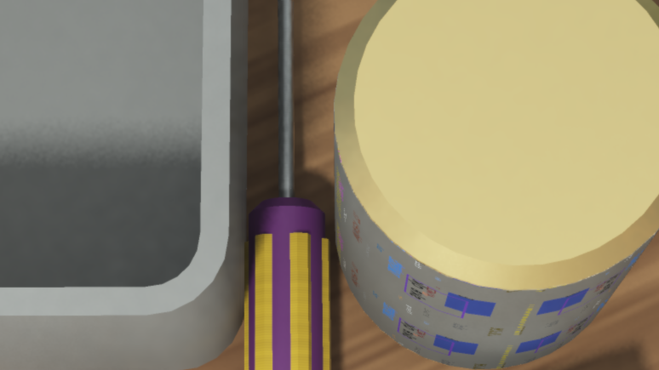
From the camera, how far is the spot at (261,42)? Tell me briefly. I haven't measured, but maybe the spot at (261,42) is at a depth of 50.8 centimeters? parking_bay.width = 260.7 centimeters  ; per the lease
Around 50.1 centimeters.

